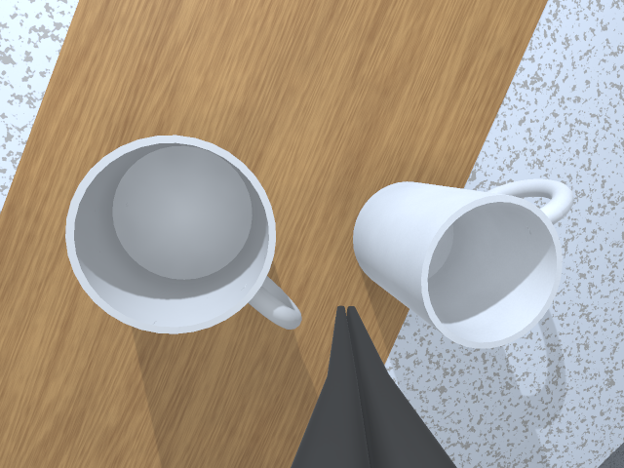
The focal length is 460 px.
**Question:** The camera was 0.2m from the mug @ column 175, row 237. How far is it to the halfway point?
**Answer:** 0.1m.

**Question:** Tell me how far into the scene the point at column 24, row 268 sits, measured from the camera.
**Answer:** Approximately 0.192m.

